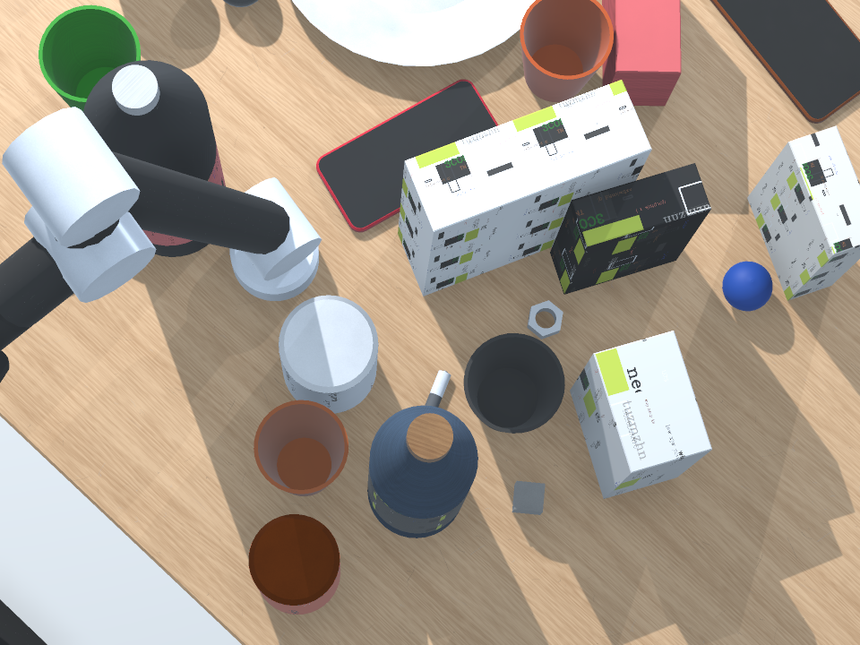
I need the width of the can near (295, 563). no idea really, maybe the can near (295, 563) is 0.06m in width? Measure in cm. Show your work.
Depth ≈ 152.3 cm
Edges: (249, 564), (339, 564)
Span in the image = 339 − 249 = 90 px
Focal length ≈ 2110 px
Actual span = depth × span in the image / focal length = 152.3 × 90 / 2110 = 6.5 cm
